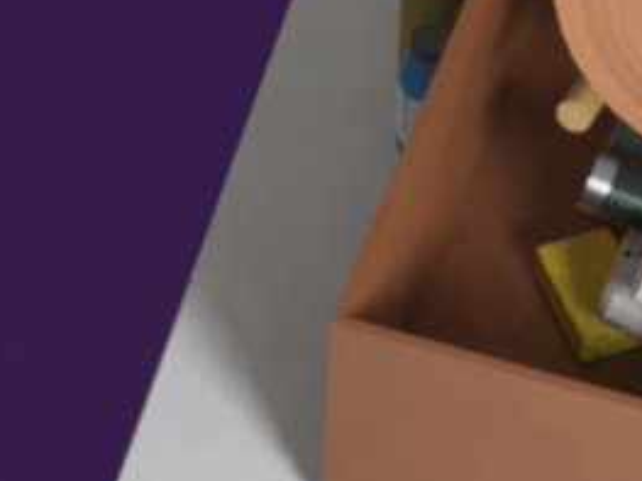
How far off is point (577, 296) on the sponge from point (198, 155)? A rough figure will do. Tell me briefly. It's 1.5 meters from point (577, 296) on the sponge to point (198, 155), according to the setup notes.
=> It comes to 1.5 meters.
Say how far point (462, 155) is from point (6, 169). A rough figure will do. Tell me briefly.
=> It comes to 1.5 meters.
